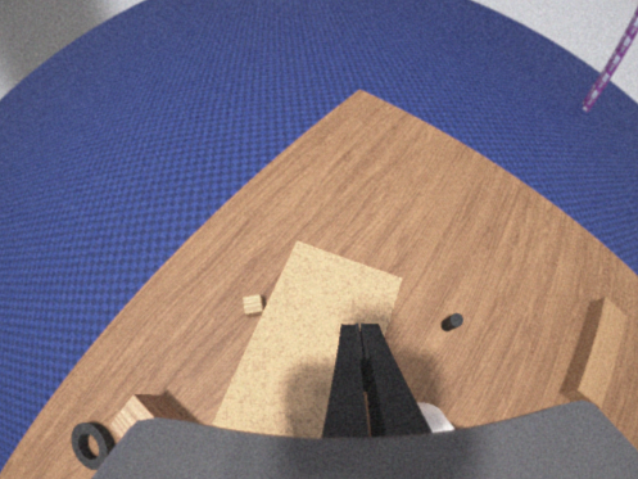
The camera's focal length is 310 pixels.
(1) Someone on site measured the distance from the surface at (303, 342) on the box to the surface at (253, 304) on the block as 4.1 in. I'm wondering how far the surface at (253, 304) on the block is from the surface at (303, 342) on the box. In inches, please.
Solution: 4.1 in.
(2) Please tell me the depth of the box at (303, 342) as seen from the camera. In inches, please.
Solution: 8.5 in.
